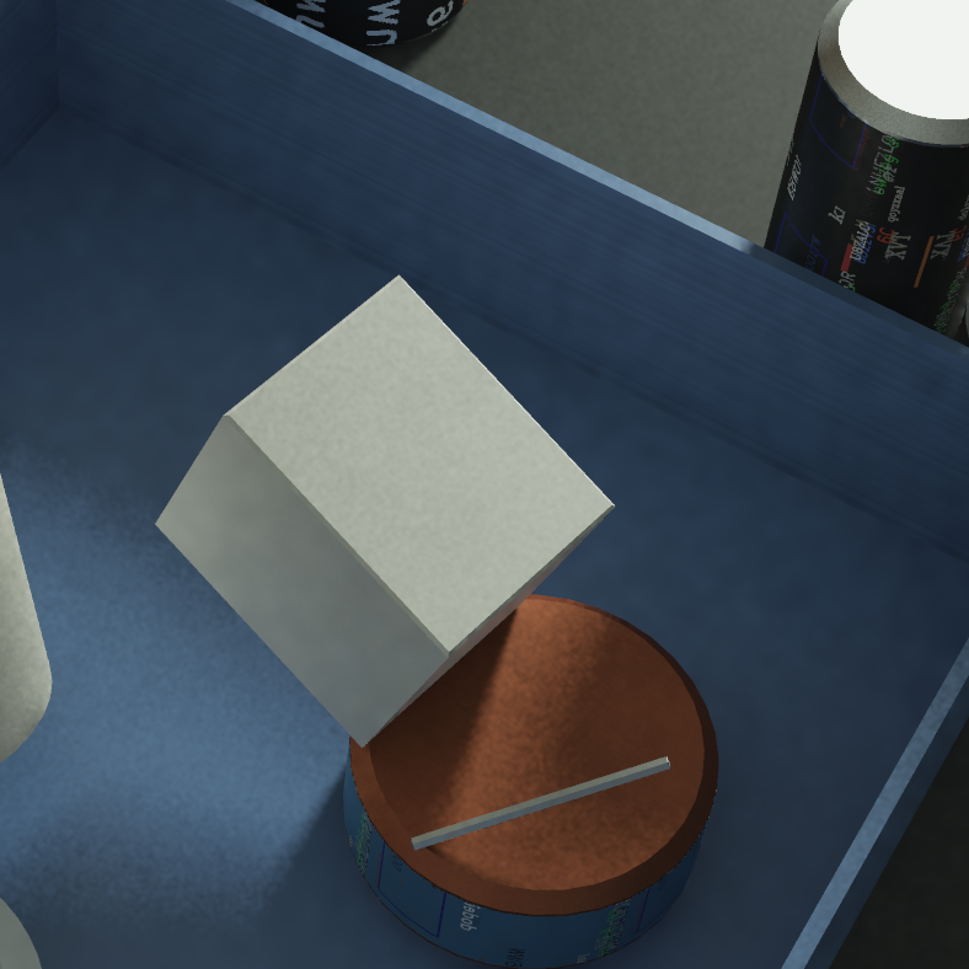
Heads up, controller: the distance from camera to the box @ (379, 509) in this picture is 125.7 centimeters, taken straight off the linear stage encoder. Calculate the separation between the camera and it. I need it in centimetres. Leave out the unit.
125.7

